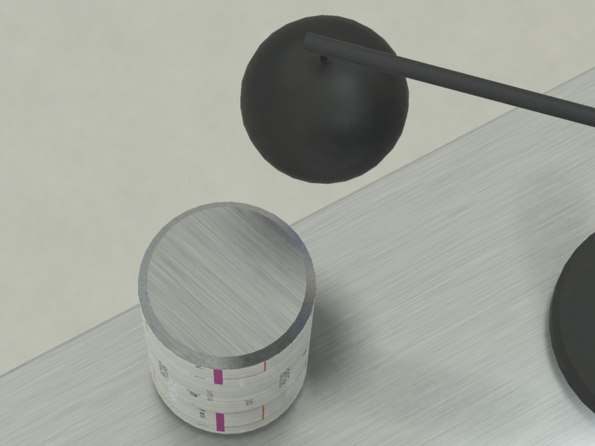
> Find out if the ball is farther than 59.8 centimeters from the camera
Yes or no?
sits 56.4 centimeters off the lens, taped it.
no
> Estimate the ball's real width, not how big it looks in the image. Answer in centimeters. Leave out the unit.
5.2
